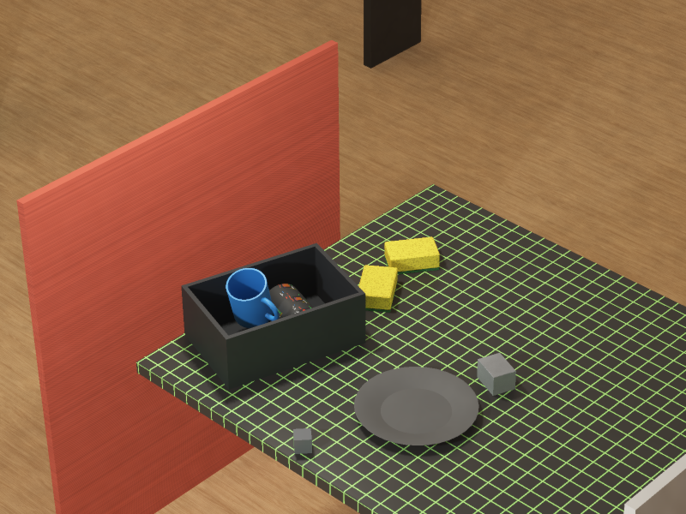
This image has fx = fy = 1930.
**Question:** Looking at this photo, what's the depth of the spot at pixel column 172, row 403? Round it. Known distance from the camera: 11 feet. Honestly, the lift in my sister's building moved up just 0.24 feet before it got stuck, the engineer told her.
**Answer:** 11 feet

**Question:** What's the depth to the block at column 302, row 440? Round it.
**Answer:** 9 feet

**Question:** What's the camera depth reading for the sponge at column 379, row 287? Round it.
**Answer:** 10 feet

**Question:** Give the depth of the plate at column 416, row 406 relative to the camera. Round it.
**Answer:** 9 feet

